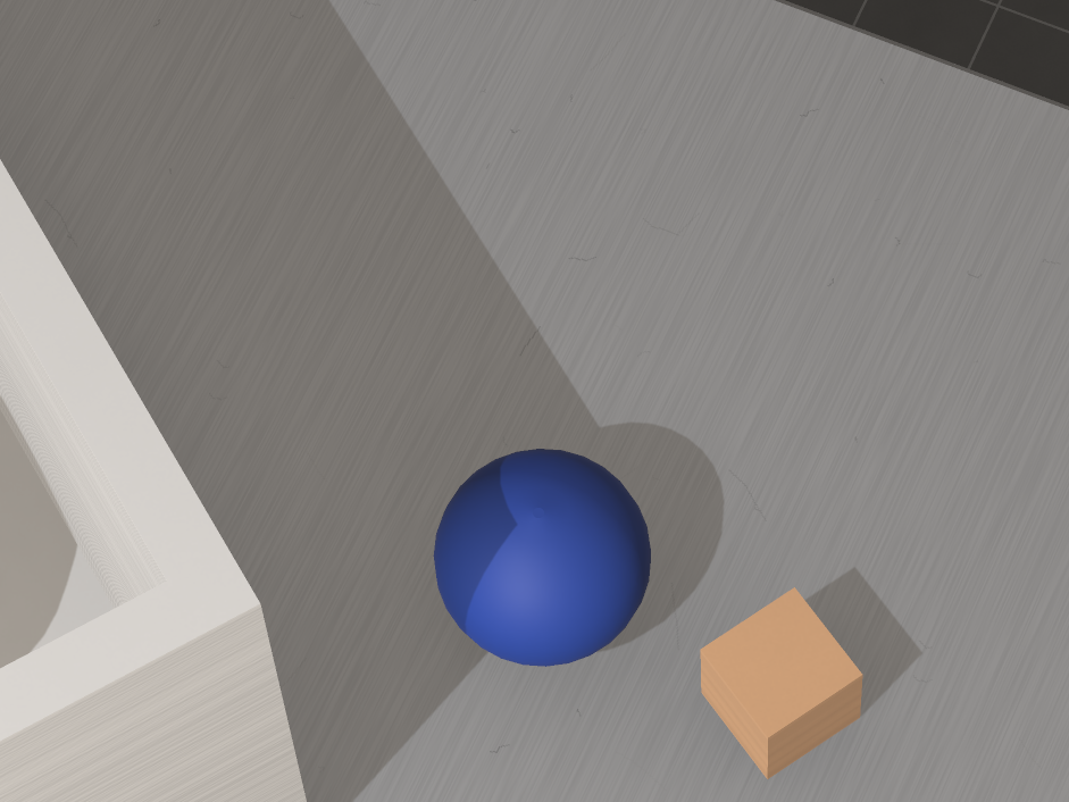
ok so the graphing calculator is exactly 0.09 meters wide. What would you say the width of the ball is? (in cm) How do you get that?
Depth: about 91.9 cm
Edge pixels: (436, 572), (649, 542)
Apparent size = sqrt((649 - 436)^2 + (572 - 542)^2) = 215 px
Focal length: about 4710 px
Physical size = depth * apparent size / focal length = 91.9 * 215 / 4710 = 4.2 cm
